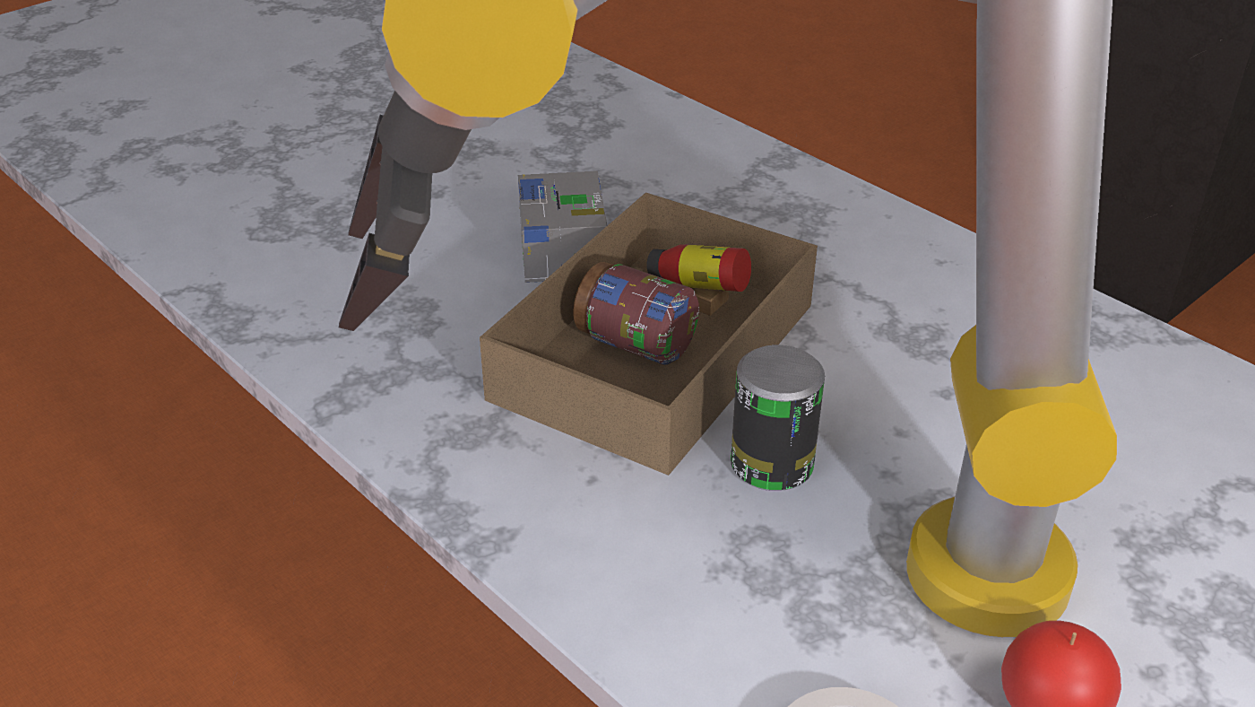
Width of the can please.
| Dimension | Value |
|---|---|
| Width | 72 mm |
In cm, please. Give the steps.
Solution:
Actual span = 7.2 cm (from the question)
So the width is 7.2 cm.
